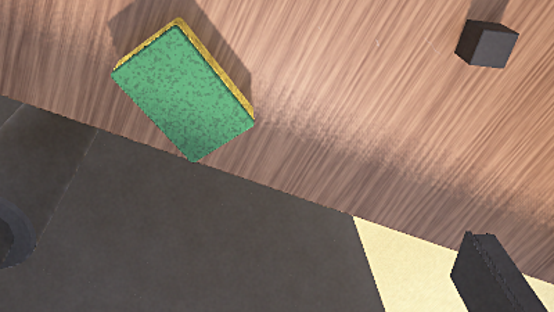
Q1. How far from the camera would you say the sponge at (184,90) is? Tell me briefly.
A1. 290 millimetres.

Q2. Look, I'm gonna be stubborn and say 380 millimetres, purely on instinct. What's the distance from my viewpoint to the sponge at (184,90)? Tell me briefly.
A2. It's about 290 millimetres away.

